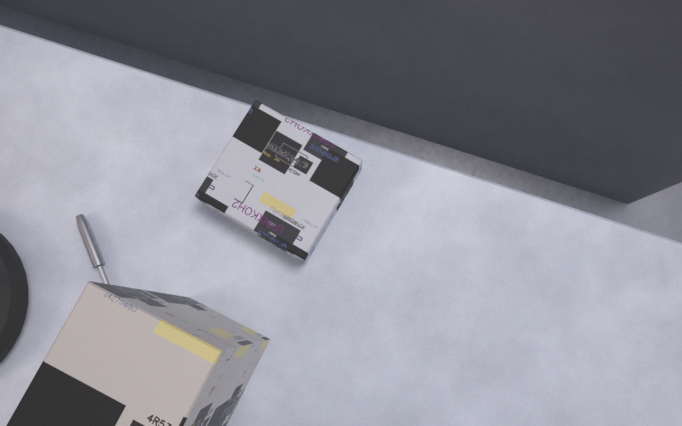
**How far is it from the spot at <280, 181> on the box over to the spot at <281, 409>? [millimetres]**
I get 145 mm.

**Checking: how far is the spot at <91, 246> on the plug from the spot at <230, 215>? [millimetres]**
Roughly 97 mm in a straight line.

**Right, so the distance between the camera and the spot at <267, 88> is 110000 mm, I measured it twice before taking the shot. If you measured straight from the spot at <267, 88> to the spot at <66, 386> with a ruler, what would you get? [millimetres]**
Around 1024 mm.

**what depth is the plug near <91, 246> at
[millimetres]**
Maybe 411 mm.

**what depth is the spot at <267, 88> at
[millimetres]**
It looks closer to 1217 mm, so I'd double-check that 110000 mm.

